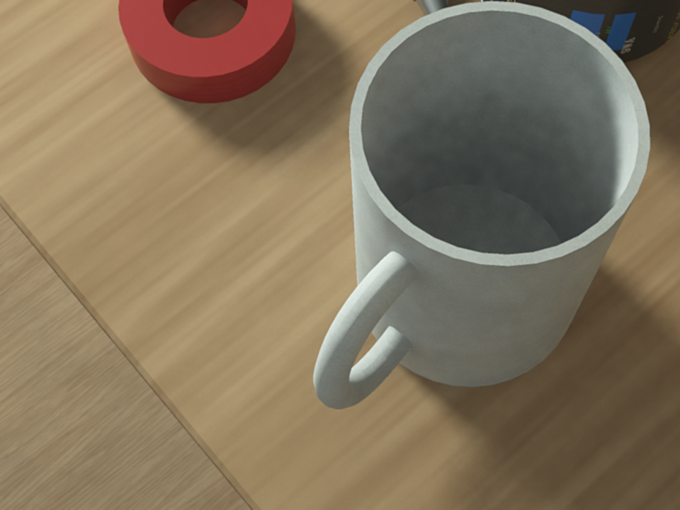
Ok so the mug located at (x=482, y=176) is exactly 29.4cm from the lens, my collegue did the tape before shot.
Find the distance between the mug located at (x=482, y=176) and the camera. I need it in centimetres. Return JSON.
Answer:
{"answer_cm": 29.4}
